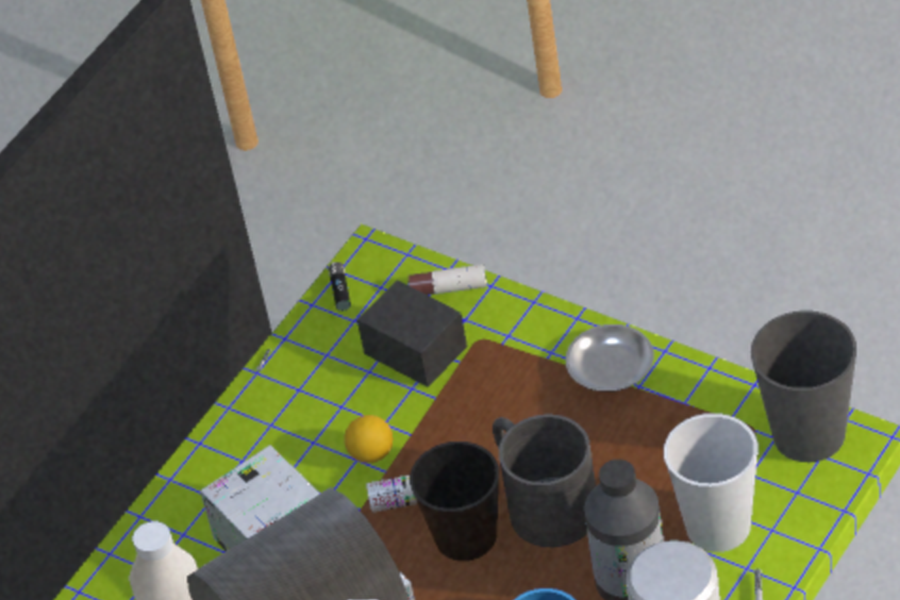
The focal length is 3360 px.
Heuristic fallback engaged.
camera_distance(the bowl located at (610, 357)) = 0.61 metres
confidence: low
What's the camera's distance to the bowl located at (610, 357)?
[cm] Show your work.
Actual span ~ 7.6 cm
Edge pixels: (566, 358), (651, 358)
Span in the image = 651 - 566 = 85 px
Depth = focal length * actual span / span in the image = 3360 * 7.6 / 85 = 300.4 cm
